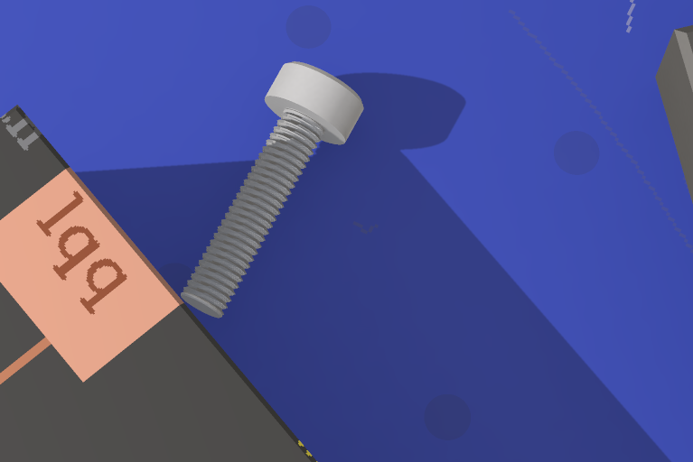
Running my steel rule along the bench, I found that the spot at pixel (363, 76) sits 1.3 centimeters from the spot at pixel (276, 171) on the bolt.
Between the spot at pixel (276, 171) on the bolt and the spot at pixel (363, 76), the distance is 1.3 centimeters.
